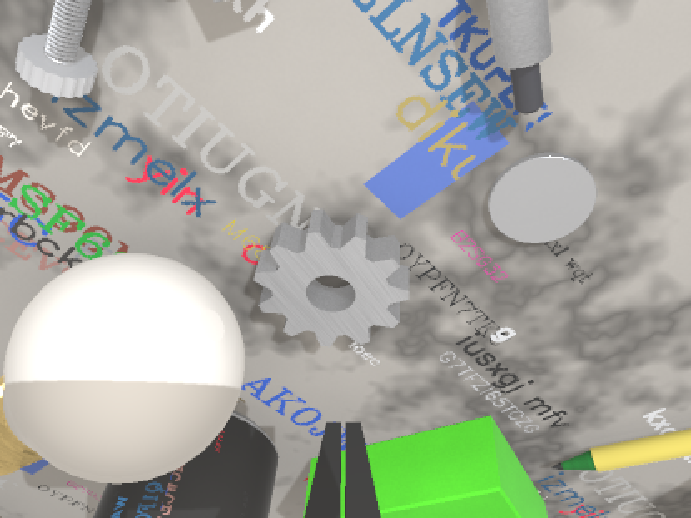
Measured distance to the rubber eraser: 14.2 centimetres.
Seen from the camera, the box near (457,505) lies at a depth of 17.6 centimetres.
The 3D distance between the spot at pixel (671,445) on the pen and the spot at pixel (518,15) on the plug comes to 14.6 centimetres.
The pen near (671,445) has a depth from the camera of 18.2 centimetres.
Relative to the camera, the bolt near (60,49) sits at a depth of 11.2 centimetres.
